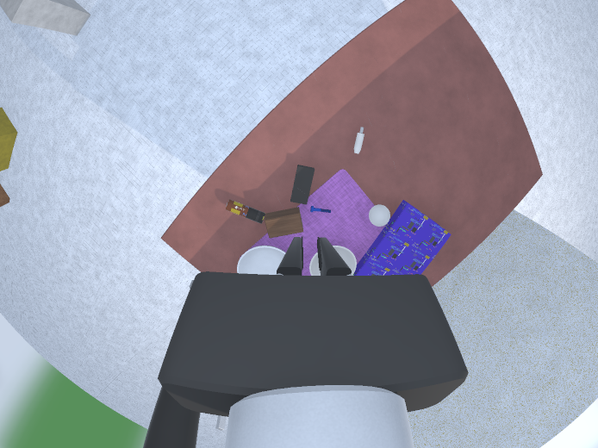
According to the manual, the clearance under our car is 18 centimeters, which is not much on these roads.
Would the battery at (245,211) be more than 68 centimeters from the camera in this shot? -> No
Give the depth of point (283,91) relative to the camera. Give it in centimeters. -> 117
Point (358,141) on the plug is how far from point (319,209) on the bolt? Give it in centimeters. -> 14
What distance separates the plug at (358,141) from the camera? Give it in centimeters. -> 42
